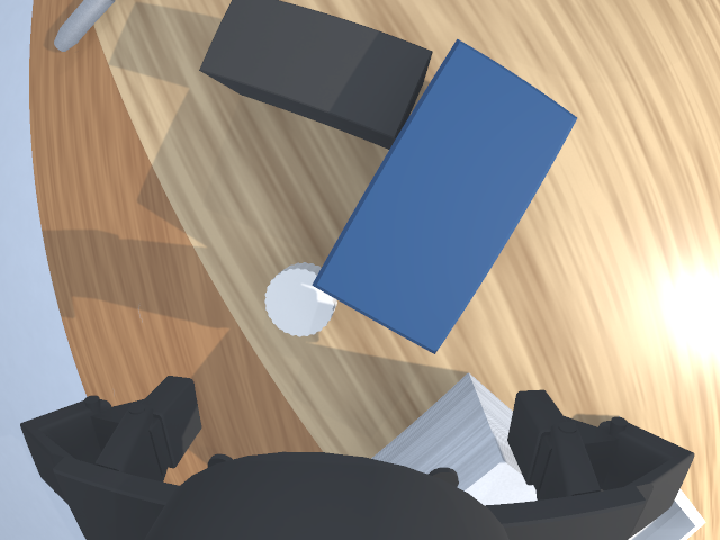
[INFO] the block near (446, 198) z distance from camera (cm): 9.7
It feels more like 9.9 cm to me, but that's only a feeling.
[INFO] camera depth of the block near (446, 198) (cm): 9.7
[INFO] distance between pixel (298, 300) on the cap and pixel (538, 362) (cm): 9.9
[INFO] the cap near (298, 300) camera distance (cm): 14.5
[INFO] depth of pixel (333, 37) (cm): 10.3
